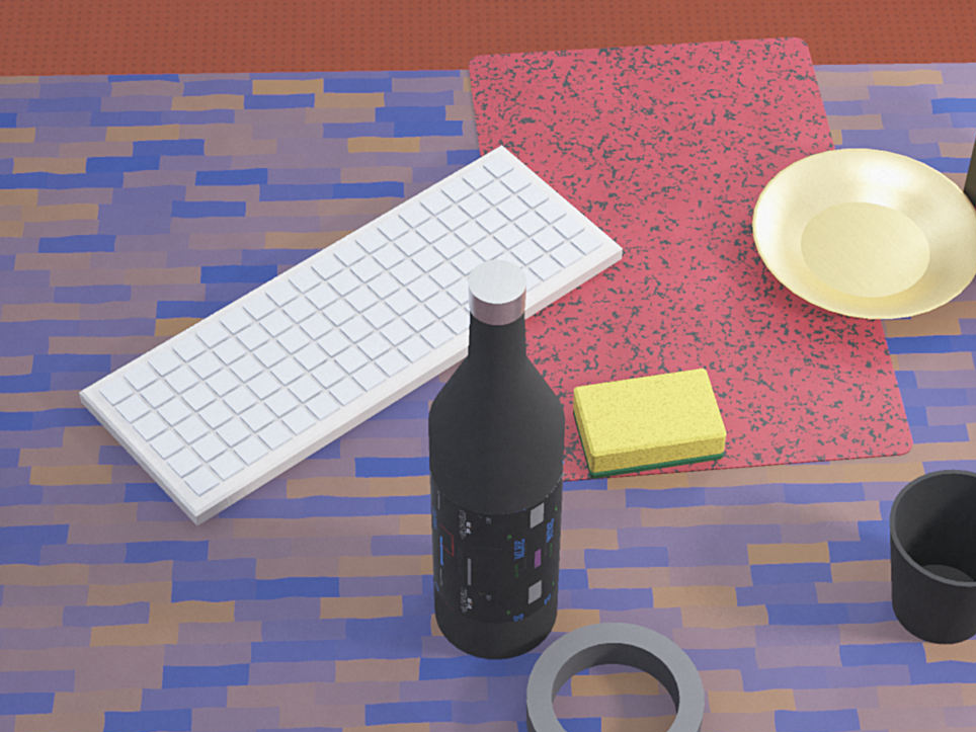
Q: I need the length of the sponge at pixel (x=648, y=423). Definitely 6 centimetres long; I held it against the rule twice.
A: 6 centimetres
